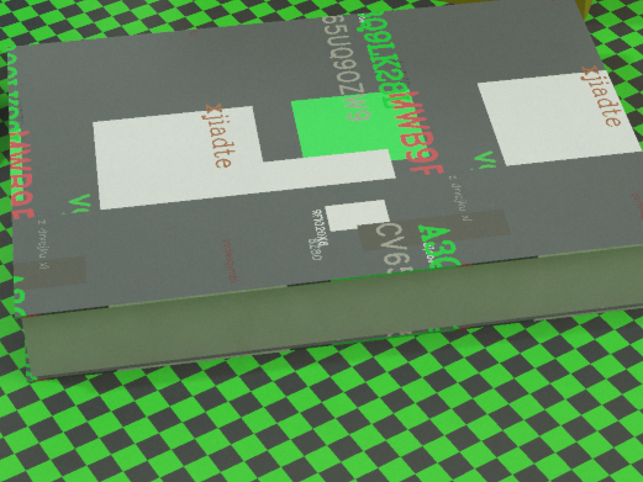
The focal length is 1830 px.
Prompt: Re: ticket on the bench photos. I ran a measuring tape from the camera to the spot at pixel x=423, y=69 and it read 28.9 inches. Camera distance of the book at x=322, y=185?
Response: approximately 26.8 inches

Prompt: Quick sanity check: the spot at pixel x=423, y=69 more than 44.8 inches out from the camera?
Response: no

